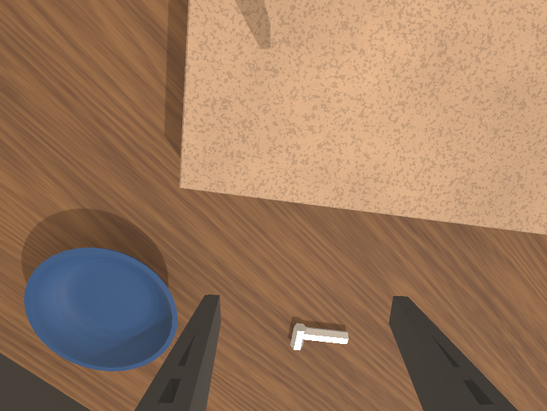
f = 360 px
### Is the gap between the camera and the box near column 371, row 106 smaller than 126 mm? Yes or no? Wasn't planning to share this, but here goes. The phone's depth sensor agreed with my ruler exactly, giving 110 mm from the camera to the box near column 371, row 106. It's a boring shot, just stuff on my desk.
yes

